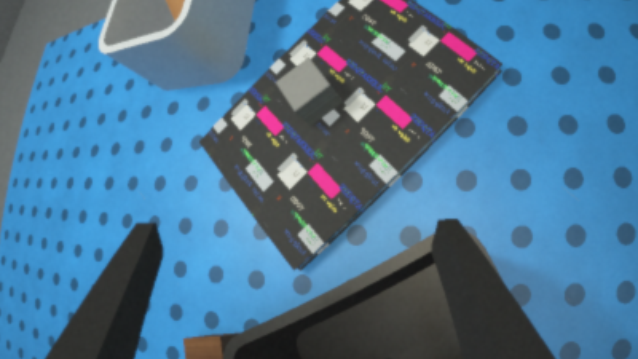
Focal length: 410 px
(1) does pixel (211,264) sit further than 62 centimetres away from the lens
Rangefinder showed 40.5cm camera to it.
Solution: no
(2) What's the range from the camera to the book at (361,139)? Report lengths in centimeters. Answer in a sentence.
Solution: The depth of the book at (361,139) is 36.3 centimetres.
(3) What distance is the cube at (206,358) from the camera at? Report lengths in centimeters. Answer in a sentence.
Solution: Relative to the camera, the cube at (206,358) sits at a depth of 33.4 centimetres.
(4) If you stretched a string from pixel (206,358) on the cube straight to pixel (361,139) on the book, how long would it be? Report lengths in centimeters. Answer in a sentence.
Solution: The segment joining pixel (206,358) on the cube and pixel (361,139) on the book has a length of 24.2 centimetres.
